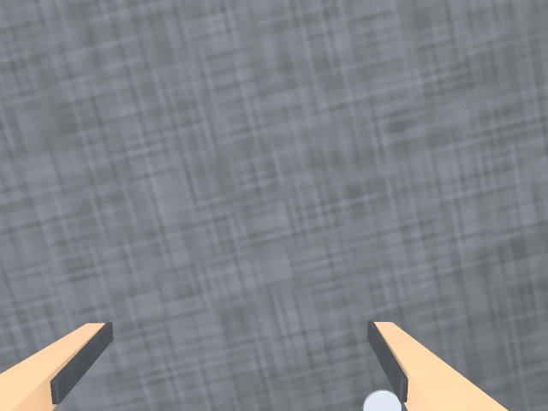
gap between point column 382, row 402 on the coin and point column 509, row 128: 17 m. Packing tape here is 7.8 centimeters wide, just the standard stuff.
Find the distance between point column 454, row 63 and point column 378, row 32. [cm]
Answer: Roughly 4.5 centimeters.
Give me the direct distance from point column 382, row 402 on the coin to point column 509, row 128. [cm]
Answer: It looks closer to 17.4 centimeters, so I'd double-check that 17 m.
